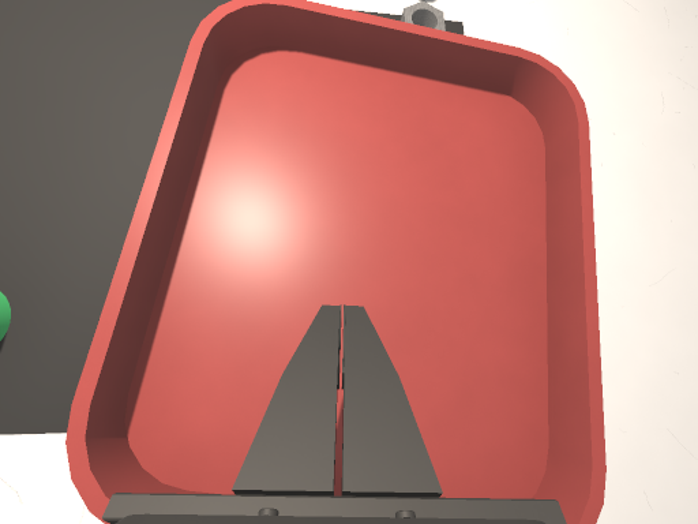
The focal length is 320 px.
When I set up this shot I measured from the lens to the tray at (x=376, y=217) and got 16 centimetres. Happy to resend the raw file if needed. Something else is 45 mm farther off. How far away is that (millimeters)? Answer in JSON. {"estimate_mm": 205}
